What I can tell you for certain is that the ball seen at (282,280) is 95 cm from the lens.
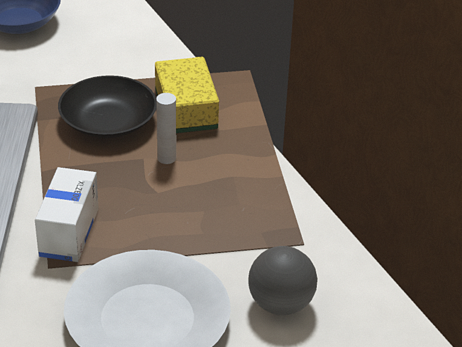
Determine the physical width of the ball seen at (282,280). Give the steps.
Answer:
Distance from the camera = 95.0 cm (given)
Endpoints: (252, 265), (313, 295)
Span in pixels = sqrt((313 - 252)^2 + (295 - 265)^2) = 68 px
Focal length: about 1180 px
Real span = distance from the camera * span in pixels / focal length = 95.0 * 68 / 1180 = 5.5 cm
